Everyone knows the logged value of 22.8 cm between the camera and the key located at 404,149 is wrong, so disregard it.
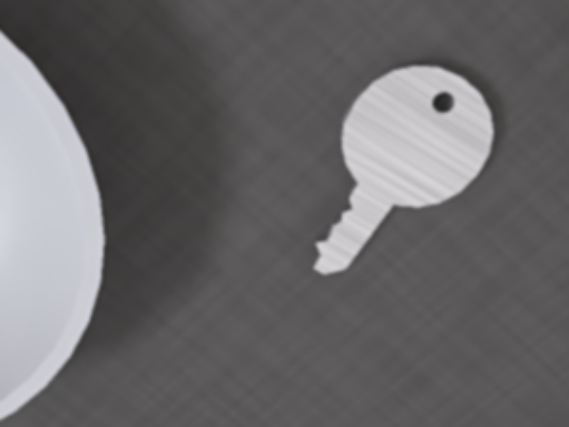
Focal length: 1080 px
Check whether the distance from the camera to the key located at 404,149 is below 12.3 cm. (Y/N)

N.

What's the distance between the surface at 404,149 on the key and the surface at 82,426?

Roughly 8.8 cm.

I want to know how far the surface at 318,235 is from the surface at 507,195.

Roughly 3.5 cm.

